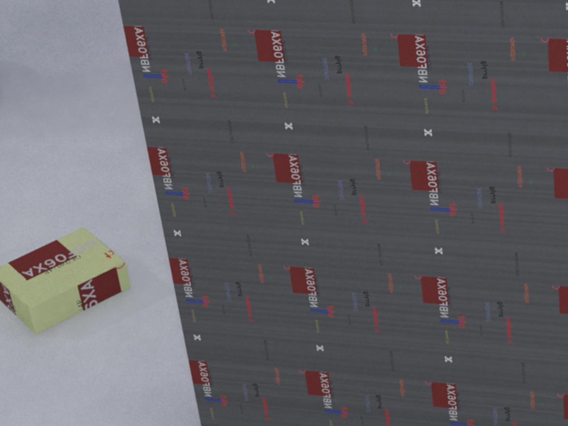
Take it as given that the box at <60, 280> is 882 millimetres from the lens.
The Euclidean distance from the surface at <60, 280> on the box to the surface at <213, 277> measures 174 millimetres.
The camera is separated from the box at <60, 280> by 882 millimetres.
